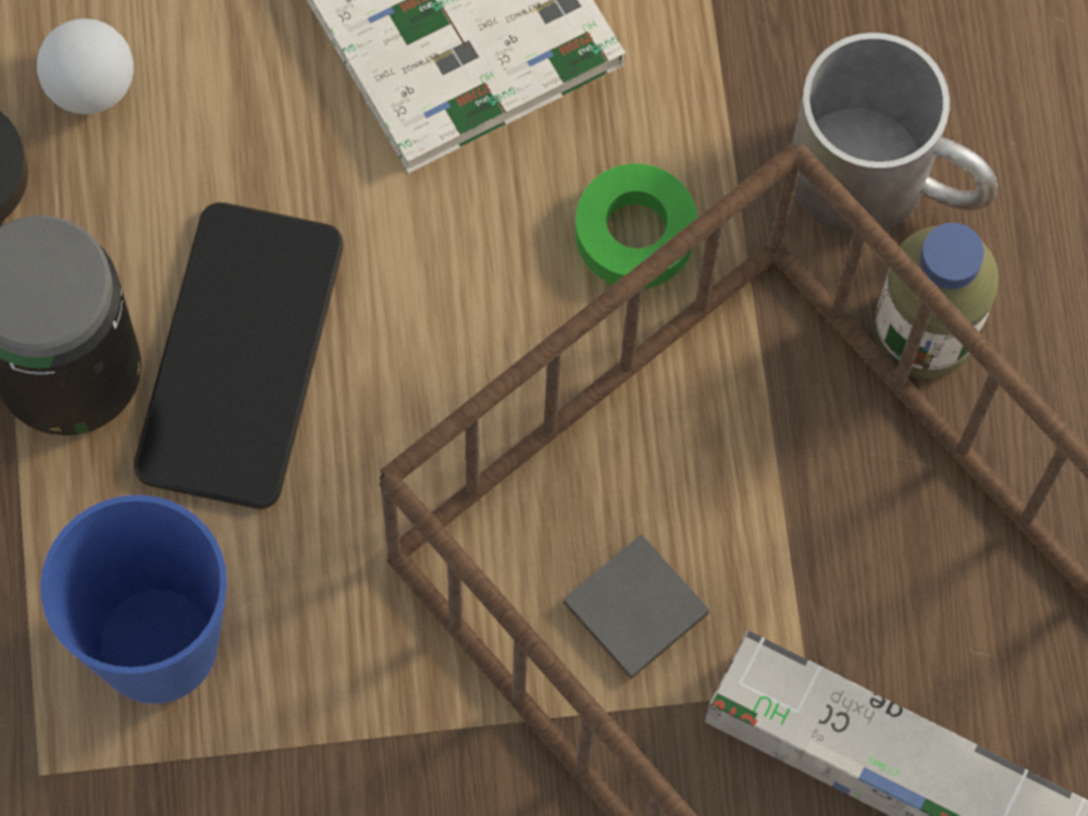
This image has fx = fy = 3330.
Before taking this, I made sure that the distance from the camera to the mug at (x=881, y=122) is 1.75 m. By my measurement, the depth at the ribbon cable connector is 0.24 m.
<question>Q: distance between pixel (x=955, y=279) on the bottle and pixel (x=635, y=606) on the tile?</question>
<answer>0.23 m.</answer>
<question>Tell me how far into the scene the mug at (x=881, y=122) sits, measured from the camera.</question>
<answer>1.75 m.</answer>
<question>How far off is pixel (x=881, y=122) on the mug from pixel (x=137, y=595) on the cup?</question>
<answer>0.46 m.</answer>
